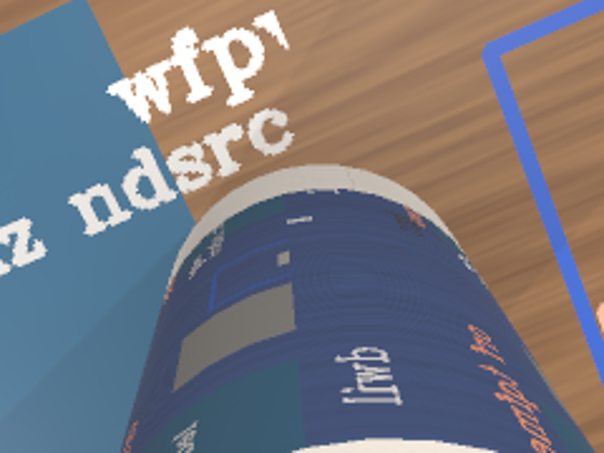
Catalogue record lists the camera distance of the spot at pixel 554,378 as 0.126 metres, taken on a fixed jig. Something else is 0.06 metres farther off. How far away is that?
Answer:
That would be 0.186 metres.
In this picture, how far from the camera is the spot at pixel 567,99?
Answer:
0.116 metres from the camera.
